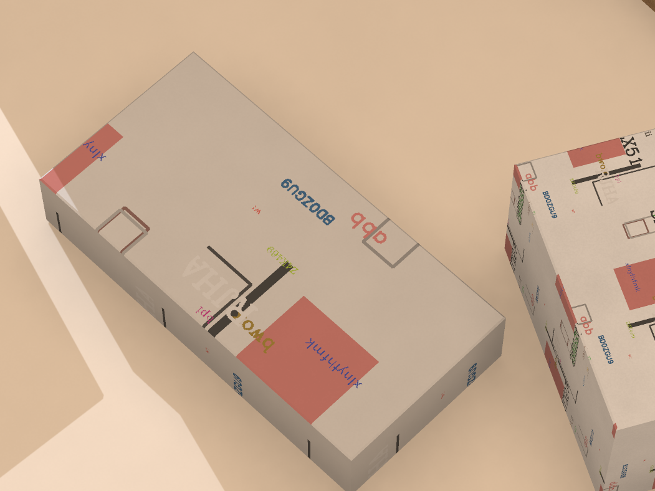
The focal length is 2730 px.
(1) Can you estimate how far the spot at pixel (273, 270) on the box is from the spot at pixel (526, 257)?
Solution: approx. 106mm
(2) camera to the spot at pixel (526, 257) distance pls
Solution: approx. 1139mm
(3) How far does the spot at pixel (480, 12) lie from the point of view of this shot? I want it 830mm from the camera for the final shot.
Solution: approx. 1239mm
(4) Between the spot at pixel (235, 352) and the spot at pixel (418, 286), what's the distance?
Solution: approx. 81mm
